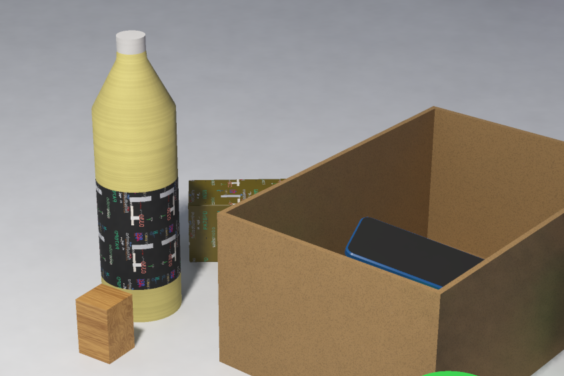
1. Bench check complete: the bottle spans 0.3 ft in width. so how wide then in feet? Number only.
0.3
